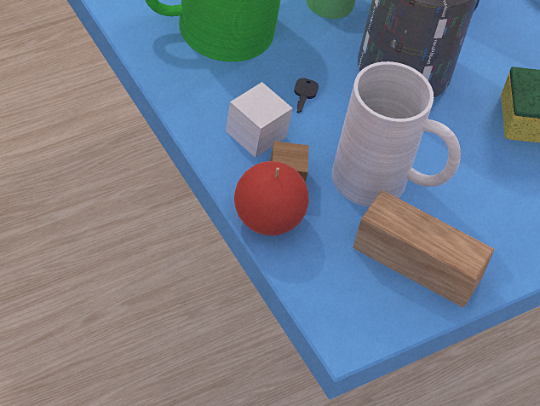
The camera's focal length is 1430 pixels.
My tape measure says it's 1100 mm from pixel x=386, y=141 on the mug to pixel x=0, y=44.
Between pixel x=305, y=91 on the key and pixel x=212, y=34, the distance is 76 mm.
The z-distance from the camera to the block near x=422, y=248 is 898 mm.
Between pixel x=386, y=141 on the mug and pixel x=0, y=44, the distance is 1100 mm.
